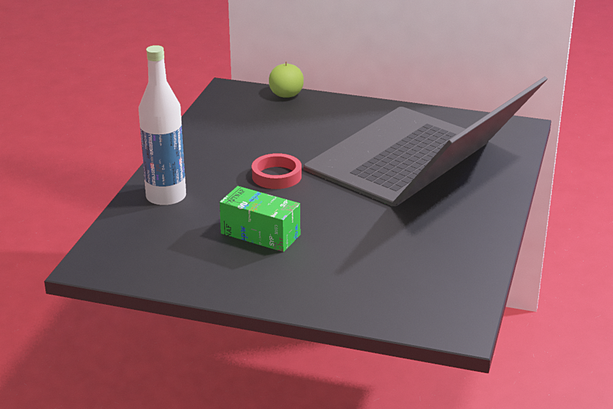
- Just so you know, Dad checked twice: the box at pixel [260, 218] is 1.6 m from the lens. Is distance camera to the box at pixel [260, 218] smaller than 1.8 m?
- yes
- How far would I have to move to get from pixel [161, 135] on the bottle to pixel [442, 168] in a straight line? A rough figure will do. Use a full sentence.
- As the crow flies, pixel [161, 135] on the bottle to pixel [442, 168] is 0.4 m.
